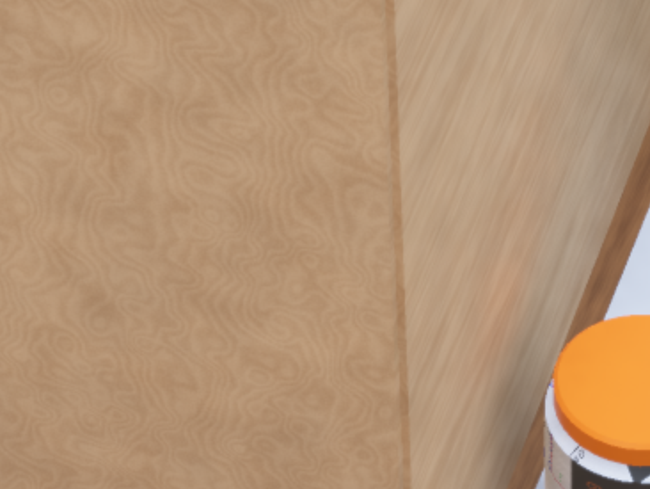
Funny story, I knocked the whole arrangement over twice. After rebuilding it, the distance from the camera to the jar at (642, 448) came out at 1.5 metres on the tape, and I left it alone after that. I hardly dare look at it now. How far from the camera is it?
1.5 metres.
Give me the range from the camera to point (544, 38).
Approximately 1.48 metres.
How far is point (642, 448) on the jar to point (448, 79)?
Approximately 0.24 metres.
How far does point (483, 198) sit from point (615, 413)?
Approximately 0.13 metres.
